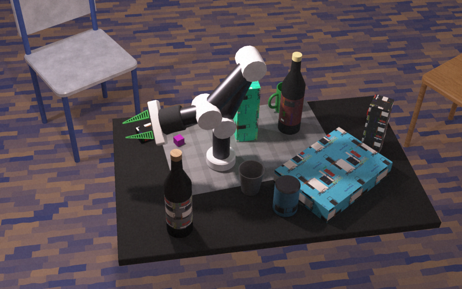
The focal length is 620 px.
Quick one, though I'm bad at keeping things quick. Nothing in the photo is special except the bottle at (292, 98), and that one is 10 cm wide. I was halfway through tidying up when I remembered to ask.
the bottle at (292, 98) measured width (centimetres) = 10
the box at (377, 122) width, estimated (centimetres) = 9
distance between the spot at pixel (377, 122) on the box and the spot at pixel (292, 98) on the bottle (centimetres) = 37
